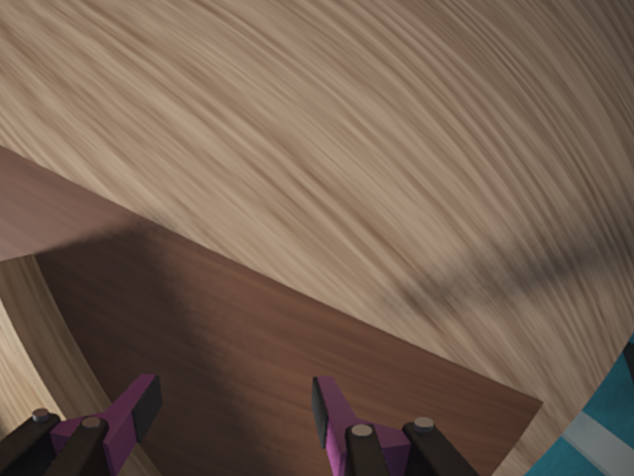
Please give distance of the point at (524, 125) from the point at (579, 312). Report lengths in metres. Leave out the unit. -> 0.112
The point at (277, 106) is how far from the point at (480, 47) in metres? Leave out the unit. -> 0.108
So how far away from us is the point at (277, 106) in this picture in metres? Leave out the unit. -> 0.138
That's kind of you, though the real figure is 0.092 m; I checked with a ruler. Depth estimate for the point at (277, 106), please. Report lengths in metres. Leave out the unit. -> 0.092
